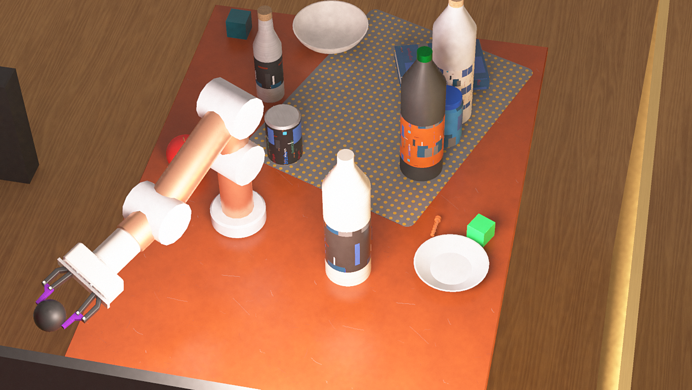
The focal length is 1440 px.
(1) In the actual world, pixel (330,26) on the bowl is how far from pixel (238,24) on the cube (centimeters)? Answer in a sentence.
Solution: I get 21 centimetres.
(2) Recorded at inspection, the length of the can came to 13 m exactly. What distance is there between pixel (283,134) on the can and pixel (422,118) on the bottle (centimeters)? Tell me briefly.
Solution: Looks like 29 centimetres.
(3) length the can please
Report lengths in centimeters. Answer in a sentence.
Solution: About 13 centimetres, going by the photo. Is 13 m a typo?
